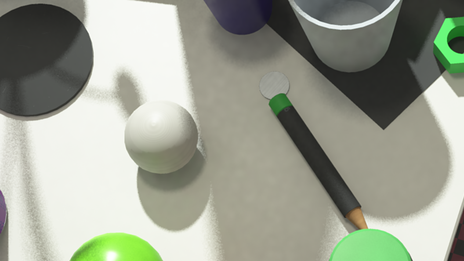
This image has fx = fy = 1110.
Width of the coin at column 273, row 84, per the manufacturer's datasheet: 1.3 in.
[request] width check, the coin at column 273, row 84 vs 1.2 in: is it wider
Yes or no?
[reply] Yes
